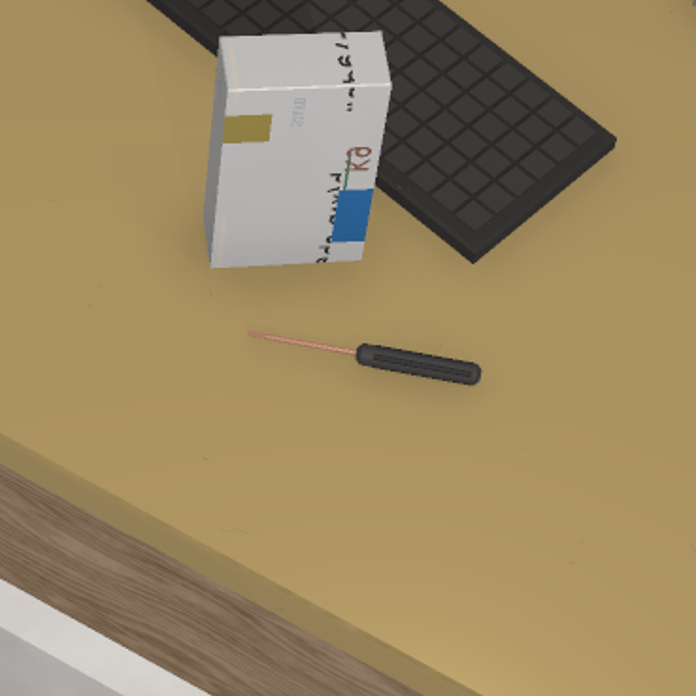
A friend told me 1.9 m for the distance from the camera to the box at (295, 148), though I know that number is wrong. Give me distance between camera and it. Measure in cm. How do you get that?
True size ≈ 9.4 cm
Edge pixels: (209, 142), (378, 157)
Size in the image = sqrt((378 - 209)^2 + (157 - 142)^2) = 170 px
Focal length ≈ 2720 px
Depth = focal length * true size / size in the image = 2720 * 9.4 / 170 = 150.4 cm
